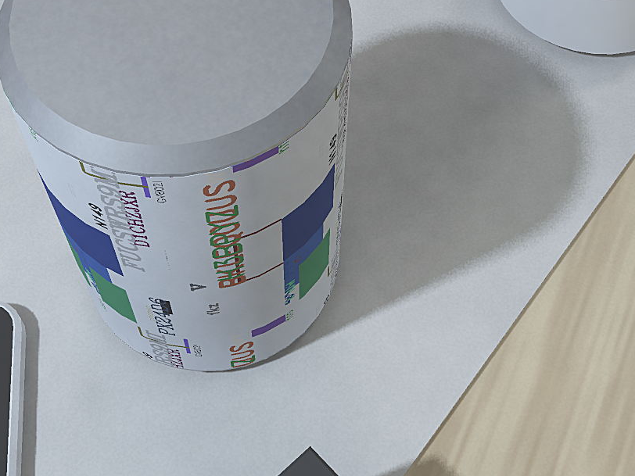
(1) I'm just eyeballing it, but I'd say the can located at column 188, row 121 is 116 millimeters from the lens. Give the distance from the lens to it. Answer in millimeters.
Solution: roughly 192 millimeters
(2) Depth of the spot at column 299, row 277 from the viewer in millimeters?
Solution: roughly 254 millimeters
